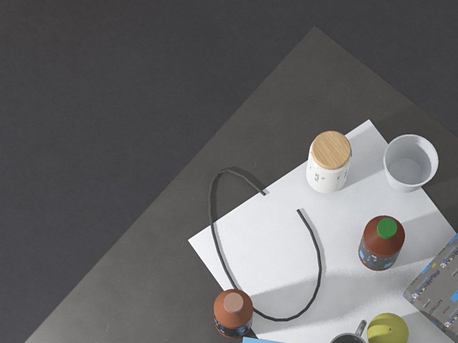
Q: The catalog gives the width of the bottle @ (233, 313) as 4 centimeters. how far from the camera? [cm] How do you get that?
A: Physical size ≈ 4.0 cm (your figure)
Opposite edges: (214, 313), (252, 313)
Size in the image = 252 − 214 = 38 px
Focal length ≈ 1390 px
Distance from the camera = focal length × physical size / size in the image = 1390 × 4.0 / 38 = 146.3 cm
